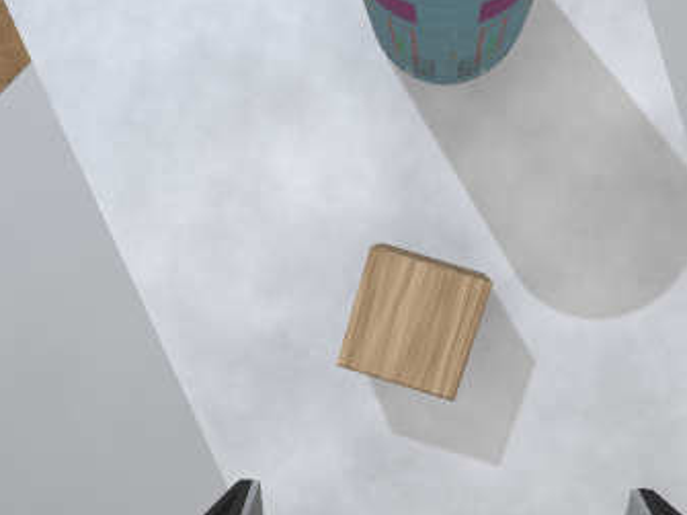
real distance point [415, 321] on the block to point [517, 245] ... 7 cm
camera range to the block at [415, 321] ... 23.1 cm
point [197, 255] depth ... 29.4 cm
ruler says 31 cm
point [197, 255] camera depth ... 31 cm
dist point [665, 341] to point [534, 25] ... 15.7 cm
